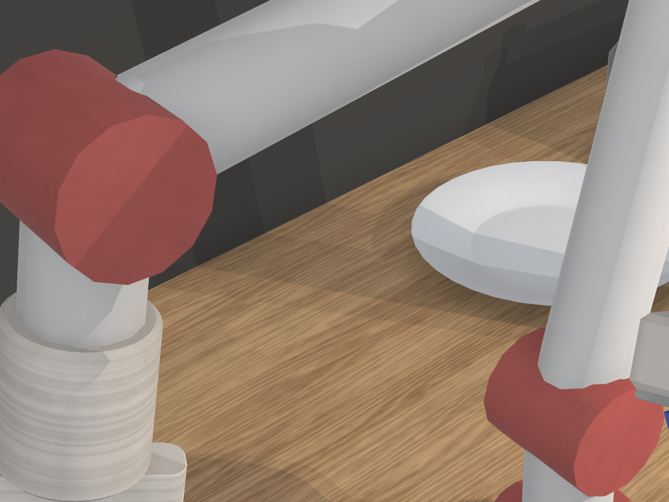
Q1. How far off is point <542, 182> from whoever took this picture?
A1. Somewhere near 54.1 inches.

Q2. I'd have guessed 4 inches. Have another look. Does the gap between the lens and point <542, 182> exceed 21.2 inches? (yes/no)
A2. Yes.

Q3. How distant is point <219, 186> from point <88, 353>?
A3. 25.5 inches or so.

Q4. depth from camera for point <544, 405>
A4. About 35.1 inches from the camera.

